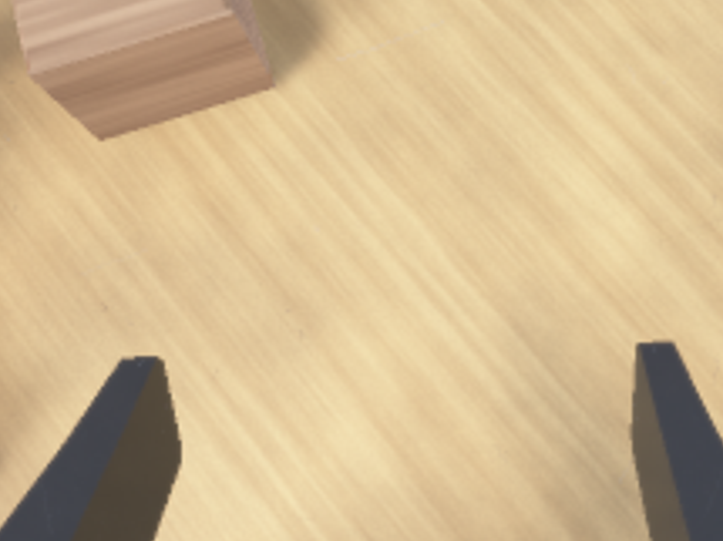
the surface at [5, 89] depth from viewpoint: 26.9 centimetres.
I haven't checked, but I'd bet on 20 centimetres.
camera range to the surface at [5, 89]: 26.9 centimetres.
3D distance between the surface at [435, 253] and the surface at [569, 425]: 5 centimetres.
